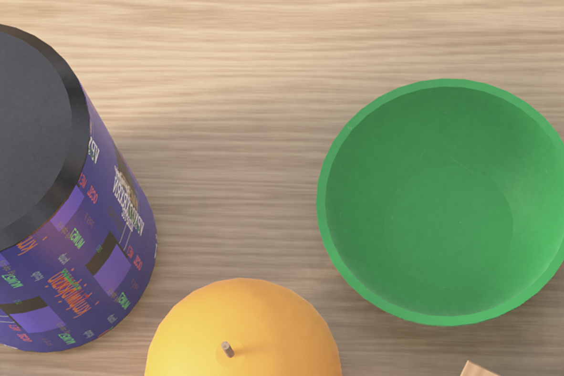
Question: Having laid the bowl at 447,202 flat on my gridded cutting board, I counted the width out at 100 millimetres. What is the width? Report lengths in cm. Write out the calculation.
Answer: Actual span = 10.0 cm (your figure)
Answer: 10.0 cm
